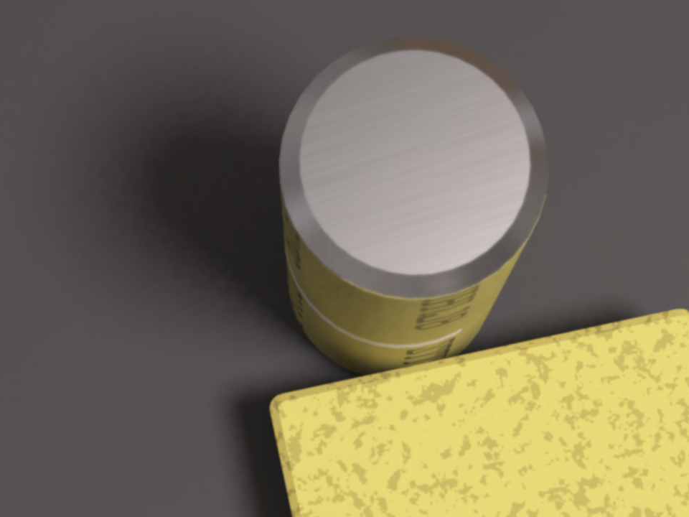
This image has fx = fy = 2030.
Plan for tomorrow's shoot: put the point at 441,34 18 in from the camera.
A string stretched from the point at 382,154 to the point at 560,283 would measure 6 in.
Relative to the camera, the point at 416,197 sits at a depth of 16 in.
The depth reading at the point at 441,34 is 21 in.
